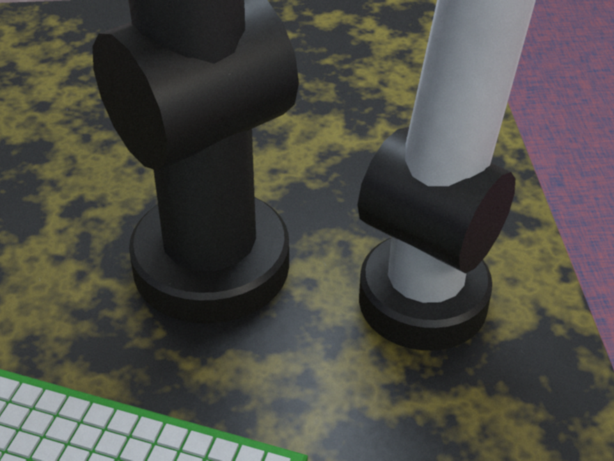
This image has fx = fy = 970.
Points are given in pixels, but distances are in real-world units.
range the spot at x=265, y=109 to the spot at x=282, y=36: 2 inches
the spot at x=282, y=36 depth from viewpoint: 26.2 inches
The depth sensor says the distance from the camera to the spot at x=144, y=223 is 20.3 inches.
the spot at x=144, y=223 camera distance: 20.3 inches
